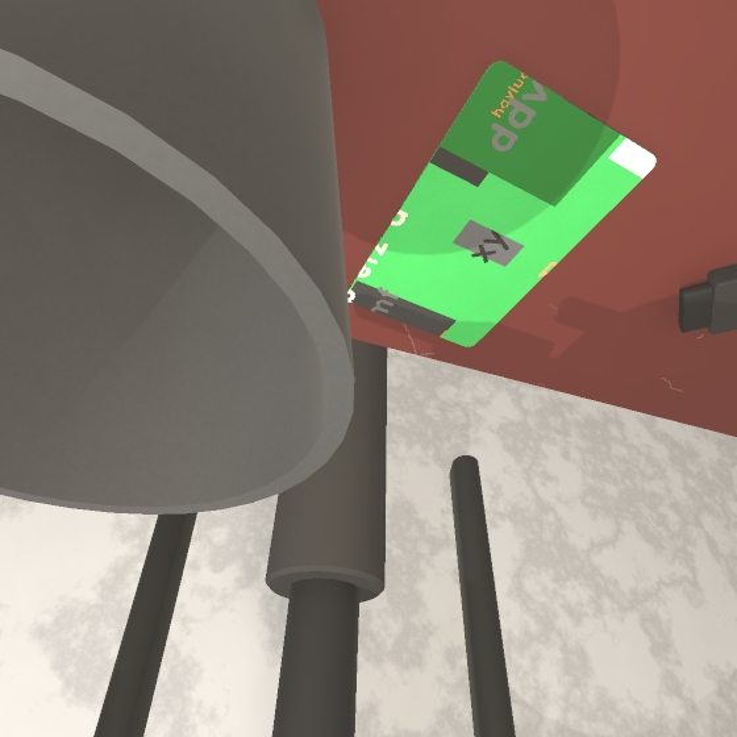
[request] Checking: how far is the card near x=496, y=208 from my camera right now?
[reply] 14.7 cm.
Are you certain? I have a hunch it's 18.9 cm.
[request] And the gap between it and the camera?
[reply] 14.7 cm.
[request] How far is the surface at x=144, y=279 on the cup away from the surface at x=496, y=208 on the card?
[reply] 9.8 cm.
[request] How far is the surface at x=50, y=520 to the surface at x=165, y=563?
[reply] 36.4 cm.
